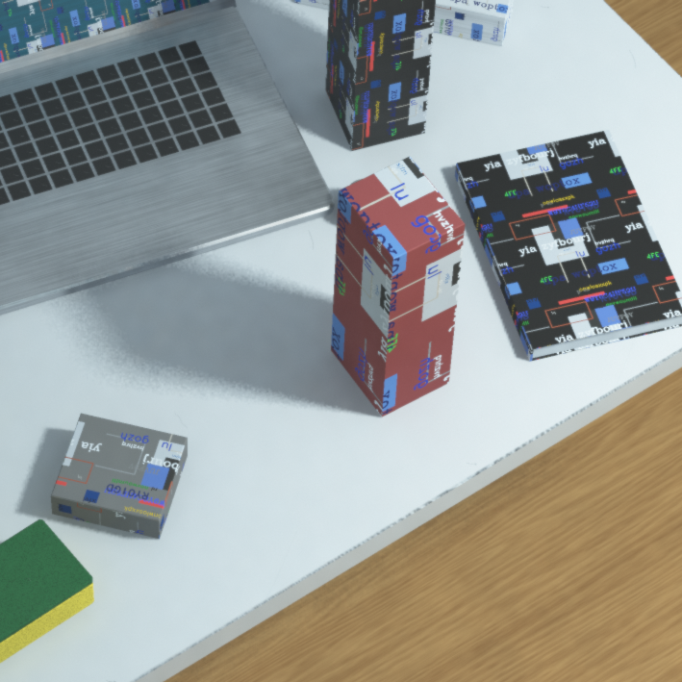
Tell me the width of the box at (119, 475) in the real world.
9 centimeters
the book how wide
14 centimeters
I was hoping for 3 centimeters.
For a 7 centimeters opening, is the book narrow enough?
no
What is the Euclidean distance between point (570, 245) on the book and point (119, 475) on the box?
44 centimeters
